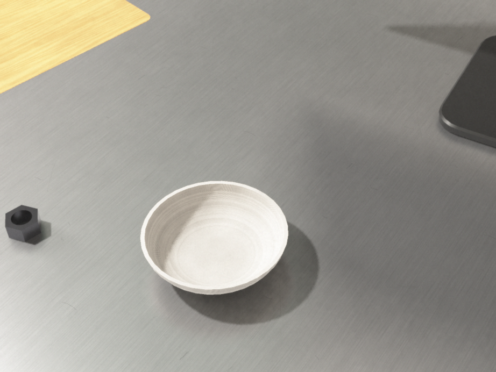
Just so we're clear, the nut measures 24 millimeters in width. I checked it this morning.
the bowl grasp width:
97 millimeters
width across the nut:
24 millimeters
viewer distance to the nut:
573 millimeters
